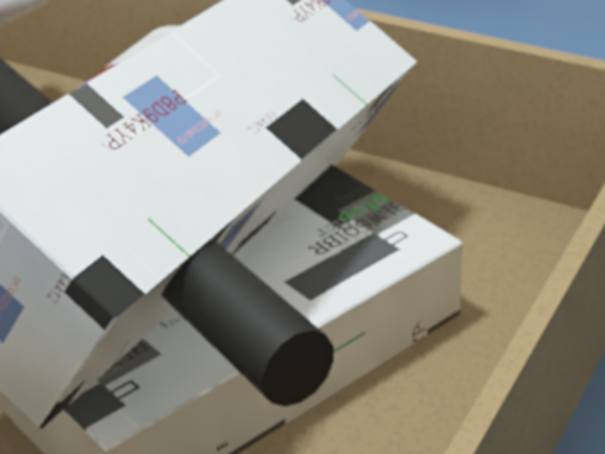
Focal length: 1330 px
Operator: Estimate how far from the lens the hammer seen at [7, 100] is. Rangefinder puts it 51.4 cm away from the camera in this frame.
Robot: 51.4 cm
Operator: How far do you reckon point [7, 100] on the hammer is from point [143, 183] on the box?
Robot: approximately 11.8 cm
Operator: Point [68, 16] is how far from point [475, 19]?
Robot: approximately 23 cm
